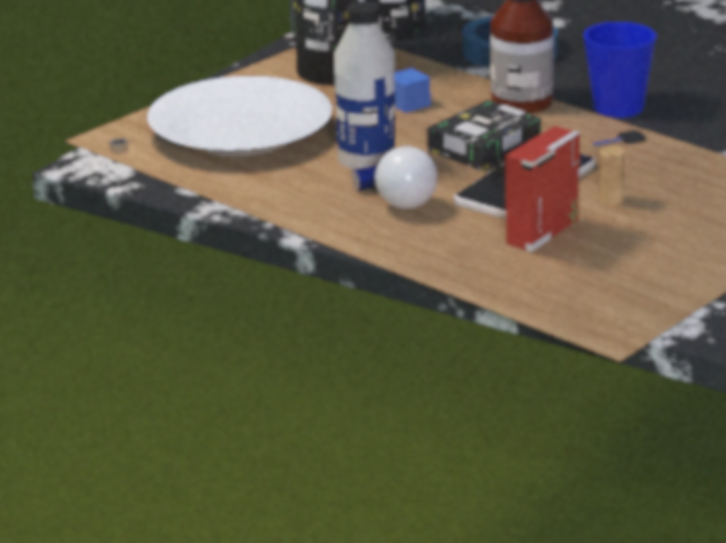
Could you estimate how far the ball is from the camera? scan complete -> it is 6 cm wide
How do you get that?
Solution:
Physical span ≈ 6.0 cm (from the question)
Endpoints: (376, 178), (437, 178)
Span in pixels = 437 - 376 = 61 px
Focal length ≈ 2230 px
Distance from the camera = focal length × physical span / span in pixels = 2230 × 6.0 / 61 = 219.3 cm
